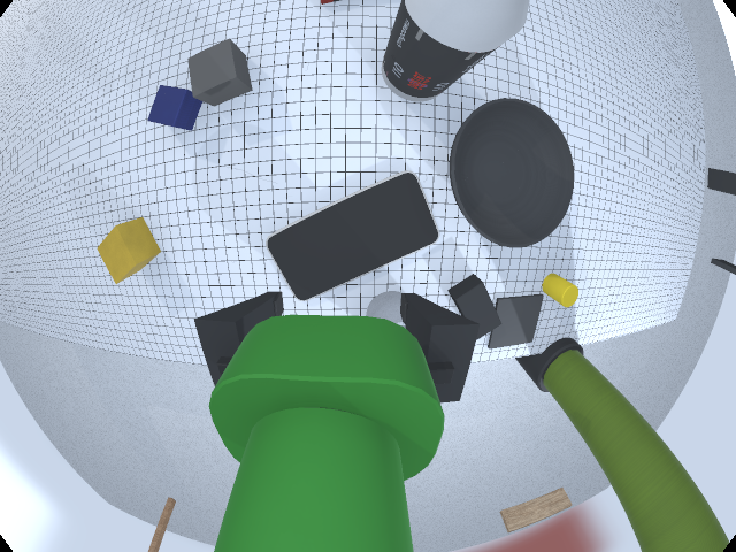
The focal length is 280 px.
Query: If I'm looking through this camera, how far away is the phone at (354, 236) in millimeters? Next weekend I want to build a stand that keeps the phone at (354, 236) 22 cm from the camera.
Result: 255 mm.
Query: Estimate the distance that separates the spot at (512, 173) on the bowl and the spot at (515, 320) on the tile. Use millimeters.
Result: 172 mm.
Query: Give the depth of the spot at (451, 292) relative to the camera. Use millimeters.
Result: 279 mm.
